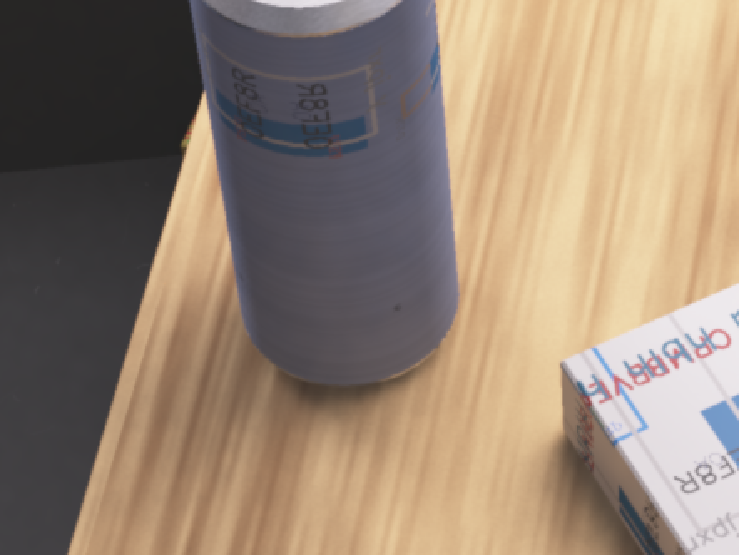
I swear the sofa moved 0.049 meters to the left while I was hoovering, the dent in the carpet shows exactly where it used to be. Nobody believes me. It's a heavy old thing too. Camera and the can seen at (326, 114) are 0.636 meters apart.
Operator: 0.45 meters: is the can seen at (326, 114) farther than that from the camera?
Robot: Yep
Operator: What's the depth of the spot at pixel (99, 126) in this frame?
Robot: About 1.347 meters
